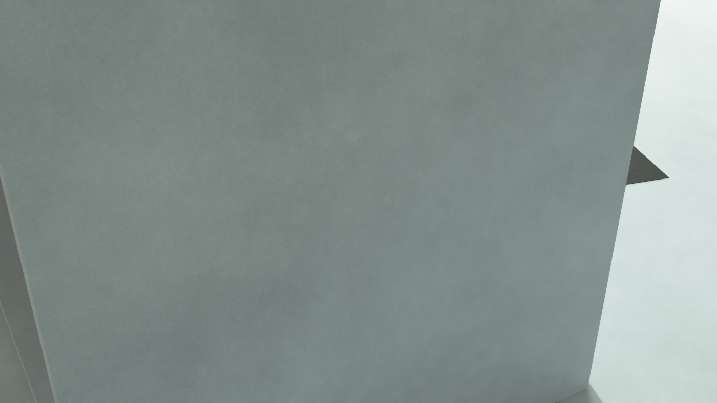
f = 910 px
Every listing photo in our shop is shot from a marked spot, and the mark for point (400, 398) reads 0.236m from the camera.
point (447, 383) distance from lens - 0.243m
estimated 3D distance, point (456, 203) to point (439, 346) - 0.043m
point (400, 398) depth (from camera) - 0.236m
